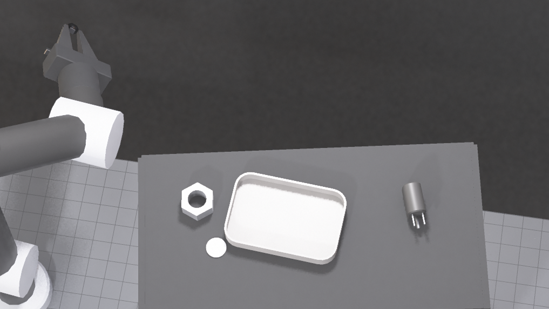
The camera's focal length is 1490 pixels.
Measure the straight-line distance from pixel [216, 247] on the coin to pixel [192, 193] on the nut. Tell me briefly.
roughly 8 cm
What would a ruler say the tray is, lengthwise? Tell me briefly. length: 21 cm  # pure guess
Approximately 14 cm.
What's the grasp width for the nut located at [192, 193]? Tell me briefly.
About 4 cm across.
